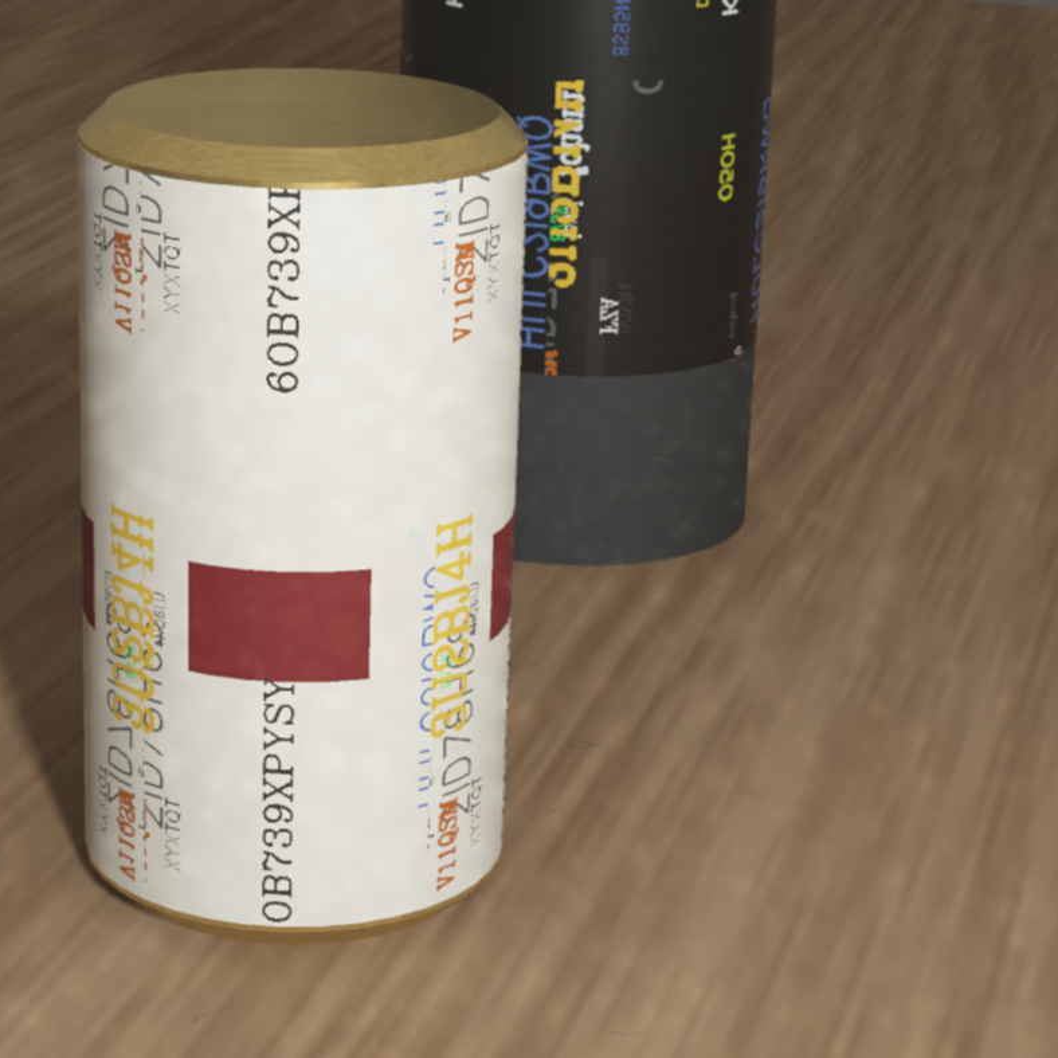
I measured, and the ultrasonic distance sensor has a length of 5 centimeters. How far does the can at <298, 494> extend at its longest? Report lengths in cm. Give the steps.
Depth ~ 46.8 cm
Edge pixels: (302, 69), (302, 943)
Apparent size = 943 - 69 = 874 px
Focal length ~ 3110 px
Real size = depth * apparent size / focal length = 46.8 * 874 / 3110 = 13.2 cm
